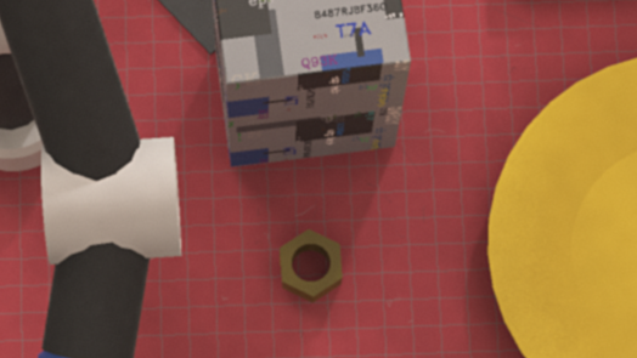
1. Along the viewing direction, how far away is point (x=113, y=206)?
112.2 cm
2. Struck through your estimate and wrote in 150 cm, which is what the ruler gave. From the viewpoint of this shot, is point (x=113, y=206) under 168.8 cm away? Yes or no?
yes
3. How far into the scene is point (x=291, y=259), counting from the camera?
184.7 cm
